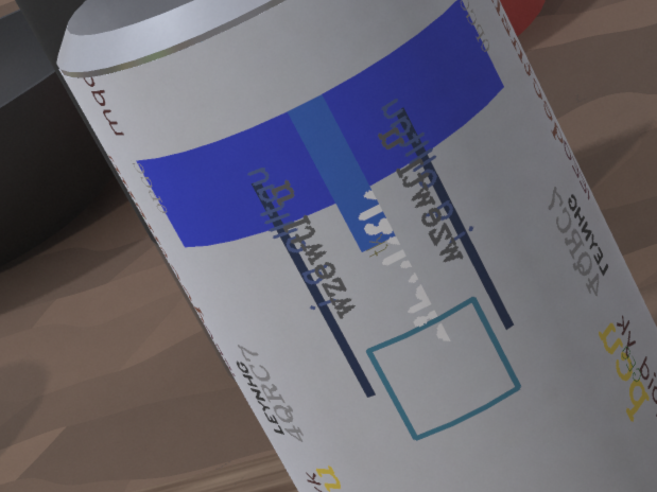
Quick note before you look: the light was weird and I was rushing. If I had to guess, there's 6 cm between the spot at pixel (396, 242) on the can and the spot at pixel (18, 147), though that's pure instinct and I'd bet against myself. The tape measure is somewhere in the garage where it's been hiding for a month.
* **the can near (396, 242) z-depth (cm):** 30
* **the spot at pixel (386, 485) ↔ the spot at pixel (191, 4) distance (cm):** 8
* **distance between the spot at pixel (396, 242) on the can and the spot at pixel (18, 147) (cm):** 35
